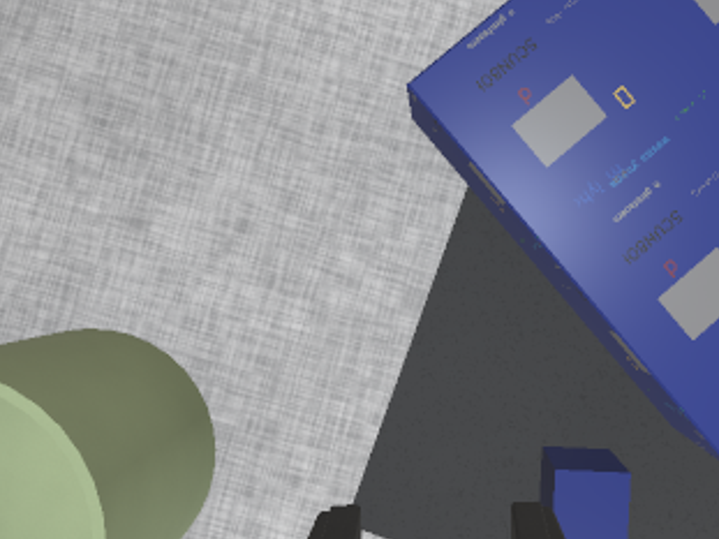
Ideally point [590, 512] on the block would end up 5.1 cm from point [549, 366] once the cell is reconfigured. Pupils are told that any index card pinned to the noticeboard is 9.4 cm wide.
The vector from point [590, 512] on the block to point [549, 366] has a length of 5.3 cm.
